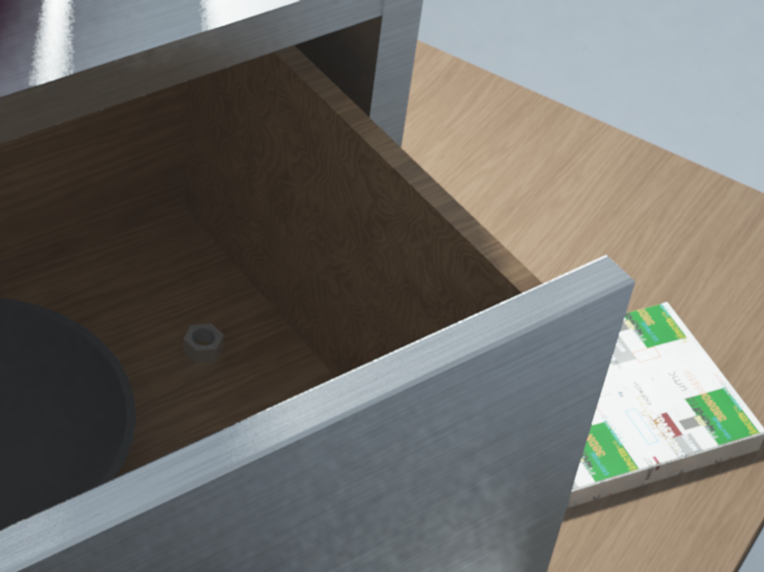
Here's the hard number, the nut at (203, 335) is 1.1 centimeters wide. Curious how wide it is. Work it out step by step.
Real size = 1.1 cm (from the question)
So the width is 1.1 cm.
